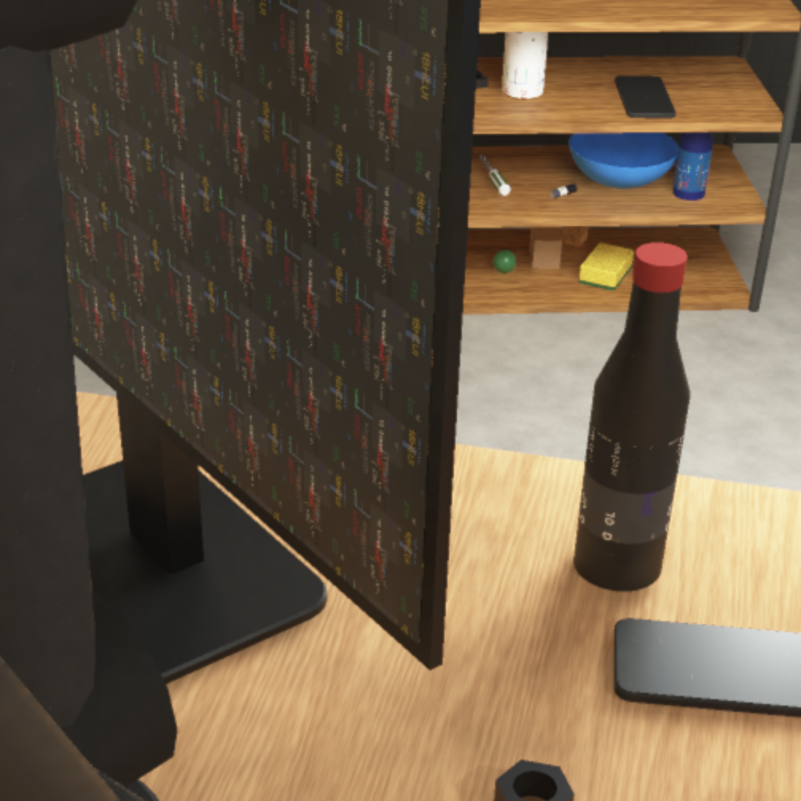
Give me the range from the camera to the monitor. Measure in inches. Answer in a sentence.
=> Measured from the camera, the monitor is 30.5 inches away.
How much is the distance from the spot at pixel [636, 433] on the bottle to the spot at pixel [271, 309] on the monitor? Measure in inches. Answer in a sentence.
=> The straight-line distance between the spot at pixel [636, 433] on the bottle and the spot at pixel [271, 309] on the monitor is 11.4 inches.
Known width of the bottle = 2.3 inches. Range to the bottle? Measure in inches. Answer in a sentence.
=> The range from the camera to the bottle is 38 inches.
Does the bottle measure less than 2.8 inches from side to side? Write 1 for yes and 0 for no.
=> 1
